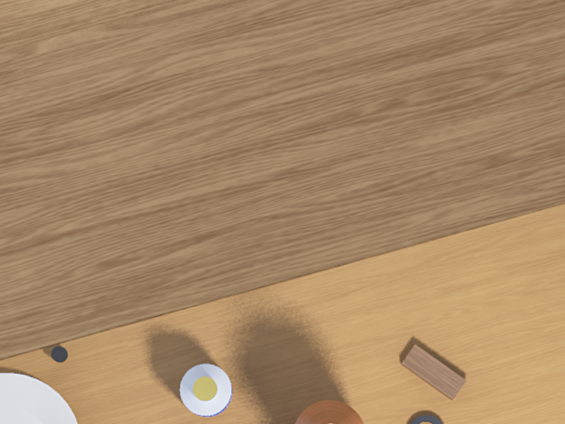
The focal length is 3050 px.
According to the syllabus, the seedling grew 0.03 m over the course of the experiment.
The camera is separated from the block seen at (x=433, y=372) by 3.83 m.
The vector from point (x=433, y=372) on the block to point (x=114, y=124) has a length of 1.15 m.
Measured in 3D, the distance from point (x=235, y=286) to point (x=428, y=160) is 0.37 m.
